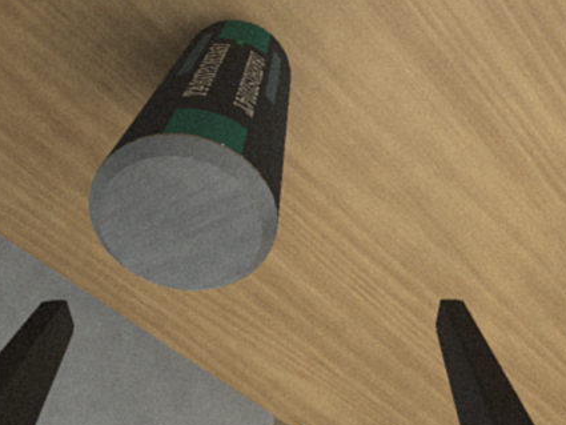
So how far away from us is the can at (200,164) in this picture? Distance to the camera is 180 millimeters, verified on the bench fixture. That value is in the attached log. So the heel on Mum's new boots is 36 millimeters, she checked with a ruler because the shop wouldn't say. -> 180 millimeters.
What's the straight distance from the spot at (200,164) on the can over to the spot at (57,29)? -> Approximately 222 millimeters.
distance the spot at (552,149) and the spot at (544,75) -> Approximately 60 millimeters.
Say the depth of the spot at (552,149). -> Approximately 369 millimeters.
